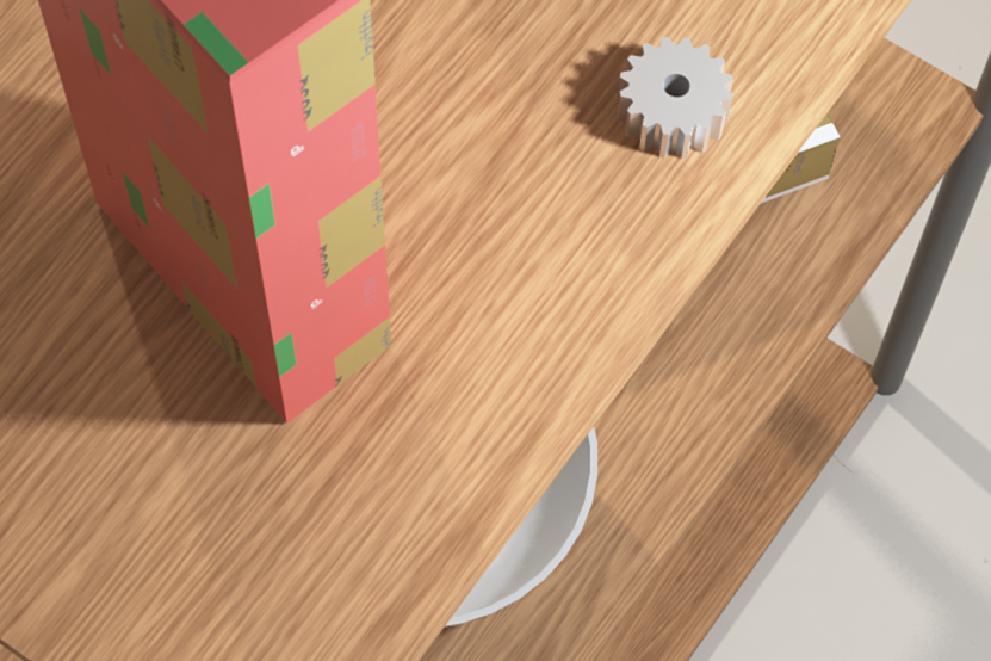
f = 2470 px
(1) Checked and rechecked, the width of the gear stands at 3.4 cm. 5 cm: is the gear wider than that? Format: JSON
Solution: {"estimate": false}
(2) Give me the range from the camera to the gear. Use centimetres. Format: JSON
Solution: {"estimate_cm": 74.3}
